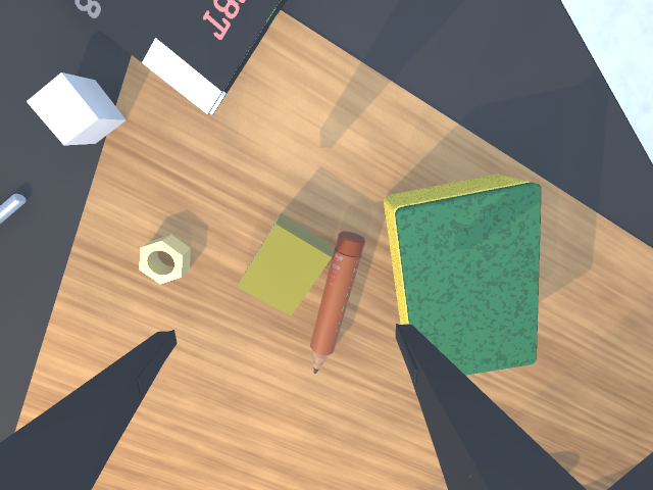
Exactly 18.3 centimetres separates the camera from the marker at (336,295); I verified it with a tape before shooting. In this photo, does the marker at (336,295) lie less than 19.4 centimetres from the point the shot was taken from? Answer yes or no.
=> Yes.
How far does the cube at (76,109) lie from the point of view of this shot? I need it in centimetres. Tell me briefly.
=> 14.3 centimetres.
